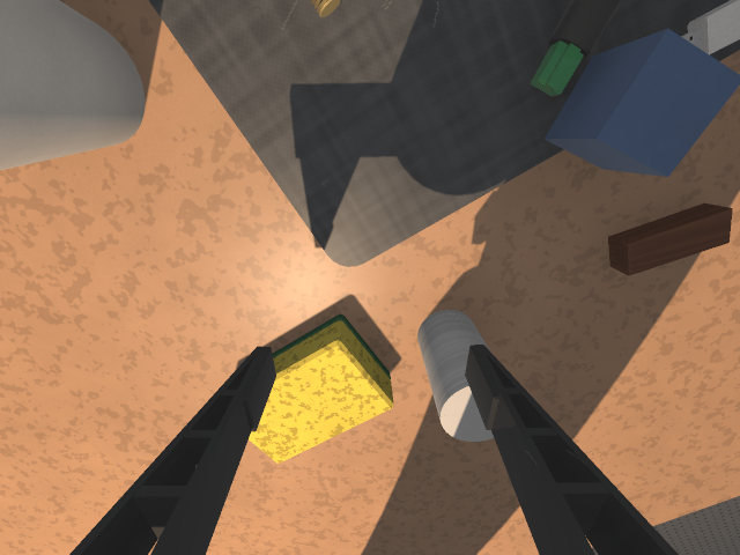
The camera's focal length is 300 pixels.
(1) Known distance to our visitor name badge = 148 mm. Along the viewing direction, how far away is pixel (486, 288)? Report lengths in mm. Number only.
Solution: 175
